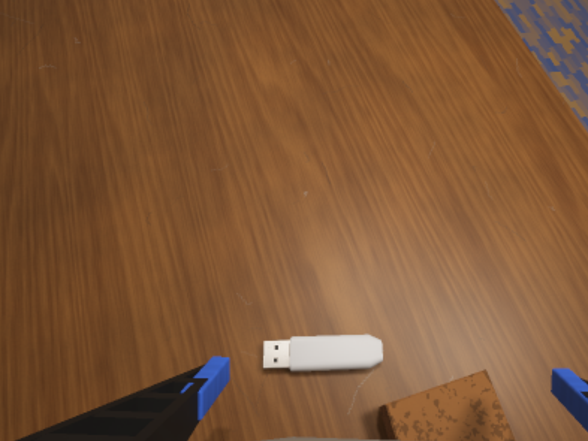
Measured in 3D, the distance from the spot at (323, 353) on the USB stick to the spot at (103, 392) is 3.8 inches.
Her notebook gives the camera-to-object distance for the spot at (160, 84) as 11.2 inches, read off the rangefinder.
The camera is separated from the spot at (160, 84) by 11.2 inches.
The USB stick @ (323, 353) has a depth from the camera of 7.9 inches.
